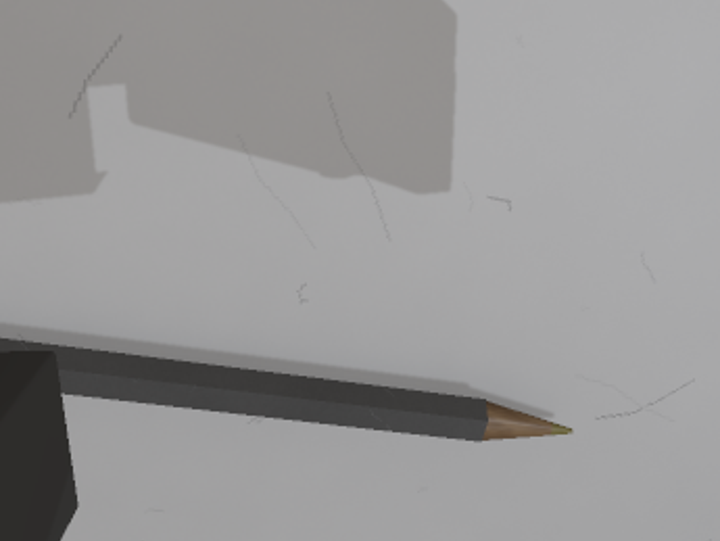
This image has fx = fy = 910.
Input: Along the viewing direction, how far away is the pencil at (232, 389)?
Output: Close to 16 cm.
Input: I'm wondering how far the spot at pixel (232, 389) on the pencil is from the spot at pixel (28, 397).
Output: About 6.9 cm.
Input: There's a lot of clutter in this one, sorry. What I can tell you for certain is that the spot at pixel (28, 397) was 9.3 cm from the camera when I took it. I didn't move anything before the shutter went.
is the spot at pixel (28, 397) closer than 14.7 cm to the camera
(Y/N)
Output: Y
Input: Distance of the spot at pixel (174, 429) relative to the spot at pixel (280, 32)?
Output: I get 7.6 cm.
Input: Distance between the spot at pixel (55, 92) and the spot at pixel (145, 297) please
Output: It comes to 3.8 cm.
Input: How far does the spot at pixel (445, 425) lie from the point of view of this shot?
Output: The camera is 17 cm from the spot at pixel (445, 425).
